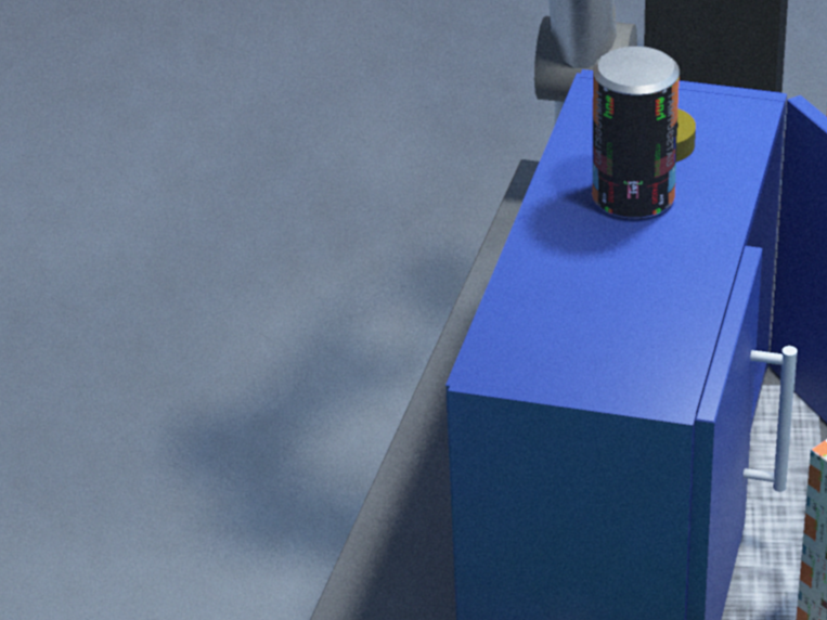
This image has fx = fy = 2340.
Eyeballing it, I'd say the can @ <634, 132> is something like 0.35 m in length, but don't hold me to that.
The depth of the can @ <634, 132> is 1.78 m.
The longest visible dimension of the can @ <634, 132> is 0.13 m.
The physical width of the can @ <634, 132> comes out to 0.06 m.
